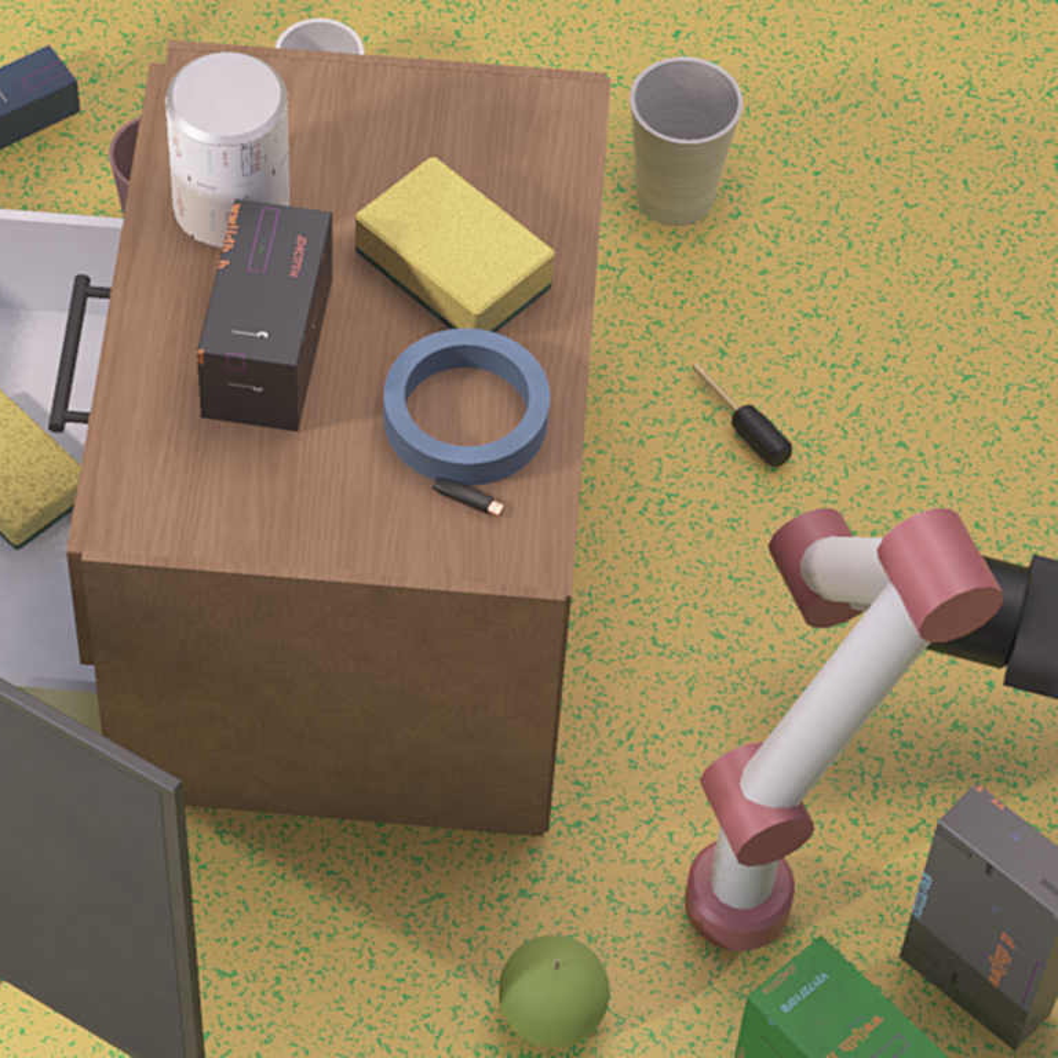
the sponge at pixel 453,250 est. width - 0.08 m.
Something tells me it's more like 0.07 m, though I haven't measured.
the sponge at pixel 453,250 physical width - 0.08 m.
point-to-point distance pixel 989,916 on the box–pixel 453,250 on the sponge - 0.52 m.
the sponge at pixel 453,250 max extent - 0.11 m.
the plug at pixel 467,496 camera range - 2.12 m.
